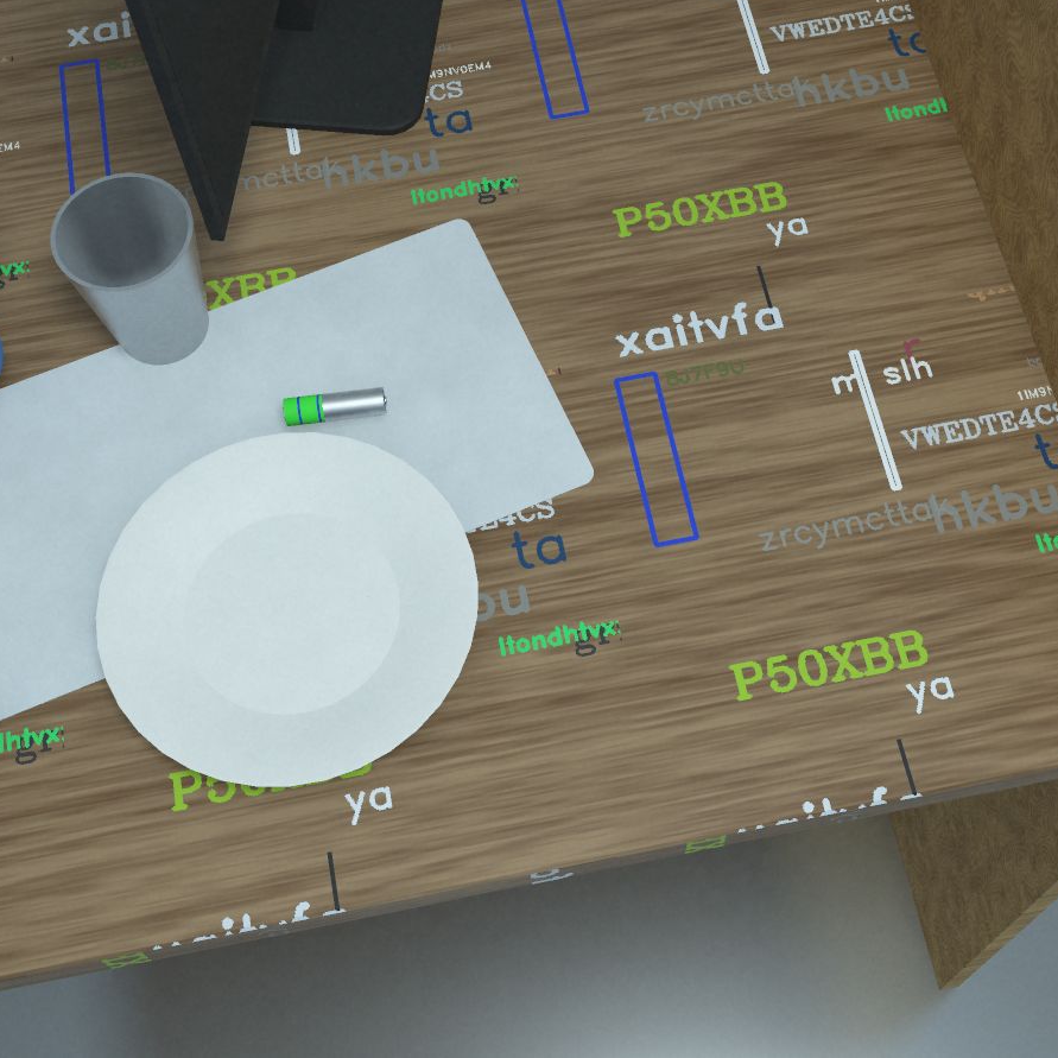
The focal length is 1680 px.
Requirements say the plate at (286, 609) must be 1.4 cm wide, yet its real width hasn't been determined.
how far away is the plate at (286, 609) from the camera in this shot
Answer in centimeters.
about 104.3 cm
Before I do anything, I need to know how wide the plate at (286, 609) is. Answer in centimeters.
about 23.3 cm
